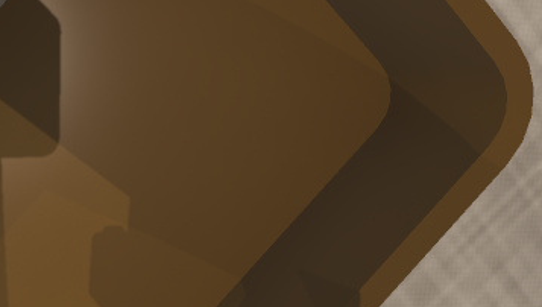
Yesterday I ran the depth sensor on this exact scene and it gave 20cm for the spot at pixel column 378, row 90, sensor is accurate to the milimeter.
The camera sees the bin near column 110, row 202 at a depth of 17.6cm.
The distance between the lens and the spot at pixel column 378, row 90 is 20cm.
